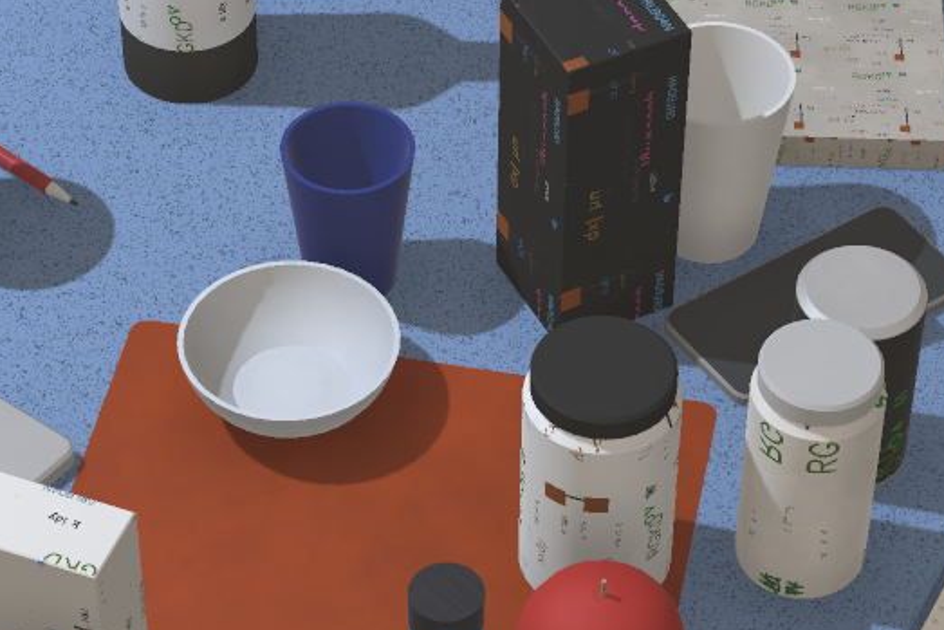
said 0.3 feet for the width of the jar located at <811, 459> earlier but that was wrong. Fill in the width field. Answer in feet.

0.2 feet, roughly.

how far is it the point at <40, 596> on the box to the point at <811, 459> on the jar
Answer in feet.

Just about 1.2 feet.

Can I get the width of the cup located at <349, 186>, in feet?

That'd be about 0.2 feet.

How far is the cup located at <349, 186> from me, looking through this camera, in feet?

Somewhere near 6.1 feet.

